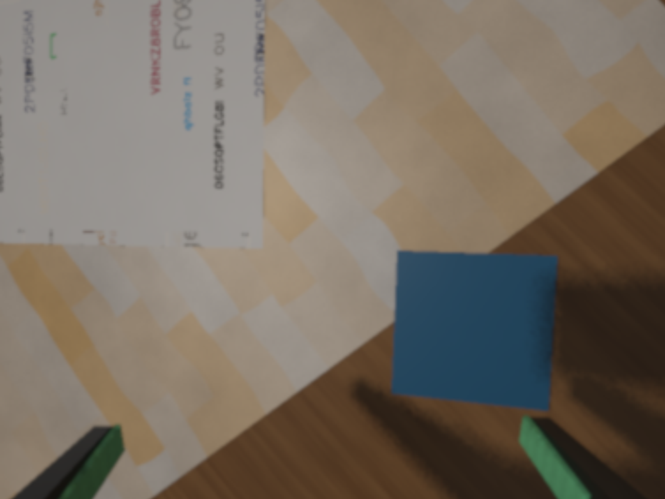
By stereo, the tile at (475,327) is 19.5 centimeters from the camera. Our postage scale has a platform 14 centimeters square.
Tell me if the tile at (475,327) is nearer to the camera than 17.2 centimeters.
no

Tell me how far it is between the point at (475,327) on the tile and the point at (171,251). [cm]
17.5 centimeters

